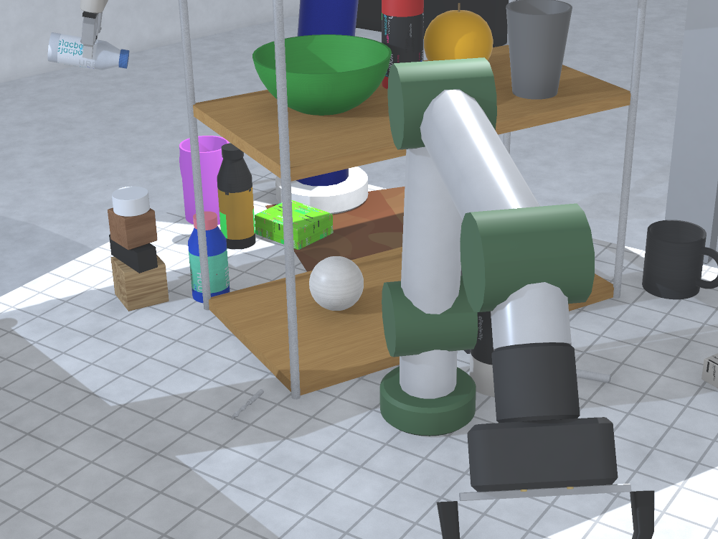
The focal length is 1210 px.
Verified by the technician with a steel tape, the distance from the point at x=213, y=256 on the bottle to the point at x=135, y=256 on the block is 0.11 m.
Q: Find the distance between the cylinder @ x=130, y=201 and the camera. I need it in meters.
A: Roughly 1.7 m
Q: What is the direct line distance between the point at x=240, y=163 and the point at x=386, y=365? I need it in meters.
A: Roughly 0.47 m
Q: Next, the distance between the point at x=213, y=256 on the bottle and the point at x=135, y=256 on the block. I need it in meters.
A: 0.11 m
